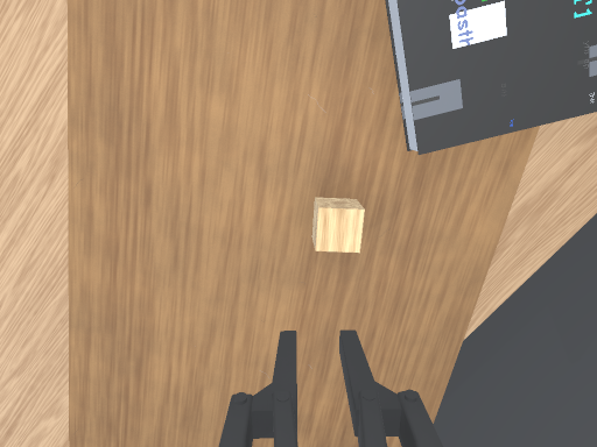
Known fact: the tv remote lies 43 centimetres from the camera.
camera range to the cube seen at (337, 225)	27.4 centimetres.
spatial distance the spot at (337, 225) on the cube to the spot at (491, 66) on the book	15.3 centimetres.
